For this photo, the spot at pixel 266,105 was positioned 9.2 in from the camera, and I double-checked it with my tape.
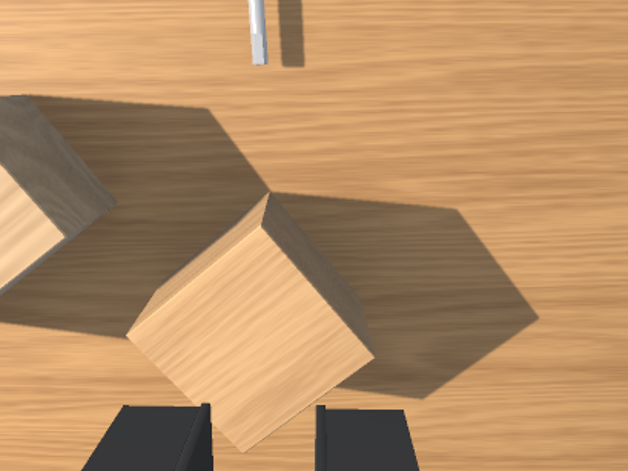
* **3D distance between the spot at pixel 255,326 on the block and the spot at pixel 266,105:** 3.4 in
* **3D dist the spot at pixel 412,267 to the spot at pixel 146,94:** 4.8 in
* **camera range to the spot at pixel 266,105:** 9.2 in
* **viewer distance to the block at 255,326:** 7.6 in
